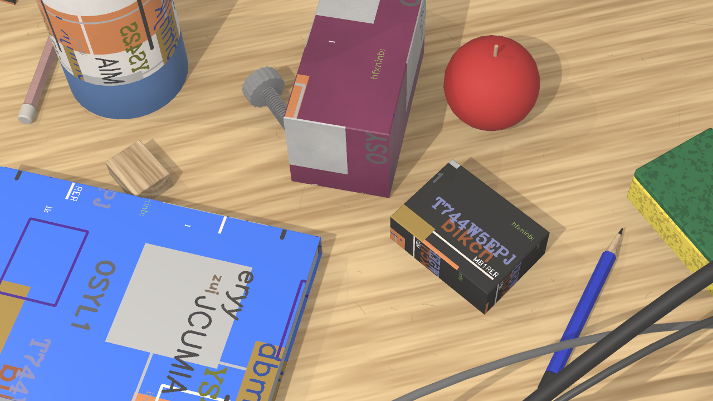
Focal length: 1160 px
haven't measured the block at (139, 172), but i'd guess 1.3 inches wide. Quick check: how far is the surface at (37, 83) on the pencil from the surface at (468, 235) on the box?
about 13.2 inches
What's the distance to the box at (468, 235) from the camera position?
about 29.2 inches
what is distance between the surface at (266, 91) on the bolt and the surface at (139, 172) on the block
about 4.2 inches
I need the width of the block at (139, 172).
about 1.6 inches
